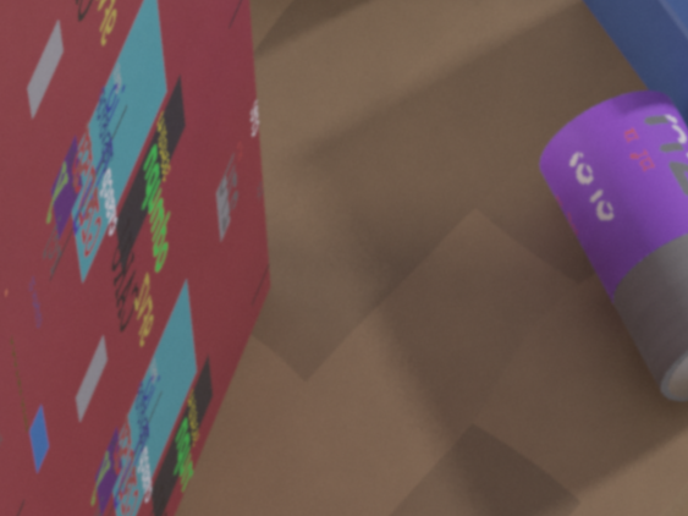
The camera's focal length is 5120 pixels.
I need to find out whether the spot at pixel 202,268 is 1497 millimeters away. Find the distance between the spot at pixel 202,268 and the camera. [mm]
Close to 1059 millimeters.
